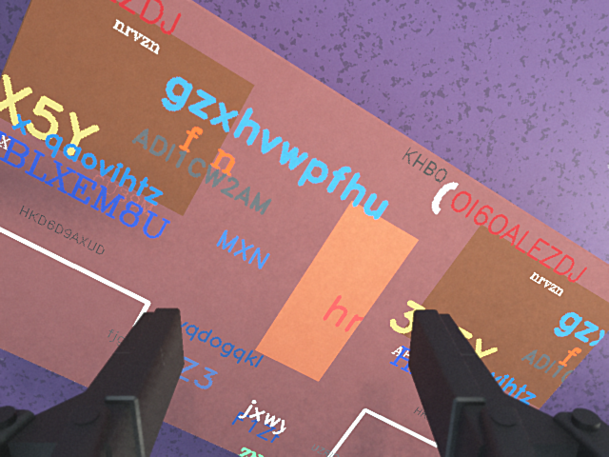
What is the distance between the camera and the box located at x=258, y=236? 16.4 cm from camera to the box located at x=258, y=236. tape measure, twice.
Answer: 16.4 cm
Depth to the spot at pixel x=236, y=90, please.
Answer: 14.9 cm
